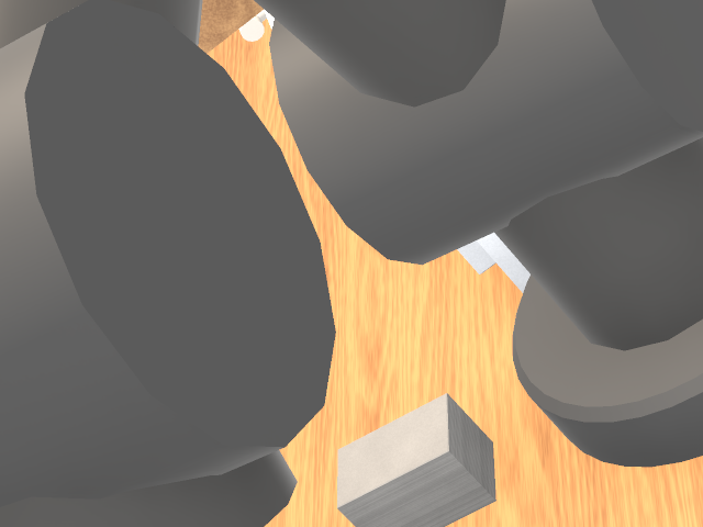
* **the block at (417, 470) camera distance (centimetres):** 97.8
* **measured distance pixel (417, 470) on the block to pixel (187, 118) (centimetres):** 40.2
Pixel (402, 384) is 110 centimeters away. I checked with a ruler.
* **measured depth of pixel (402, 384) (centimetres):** 110
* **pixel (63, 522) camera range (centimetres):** 58.4
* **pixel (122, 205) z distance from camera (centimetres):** 57.1
